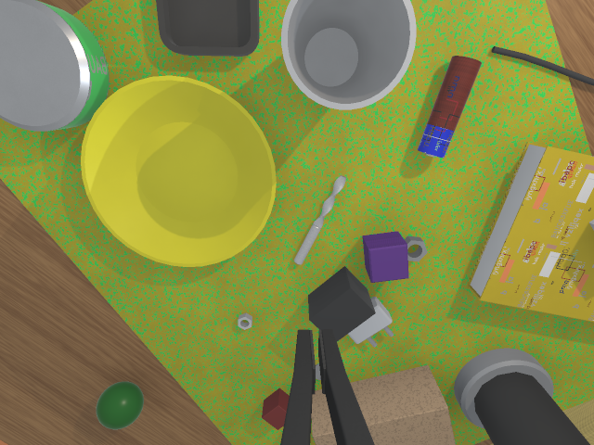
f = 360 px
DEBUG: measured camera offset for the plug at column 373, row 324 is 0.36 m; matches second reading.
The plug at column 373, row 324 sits 0.36 m from the camera.
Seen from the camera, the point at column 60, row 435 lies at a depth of 0.44 m.
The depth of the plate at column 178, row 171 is 0.32 m.
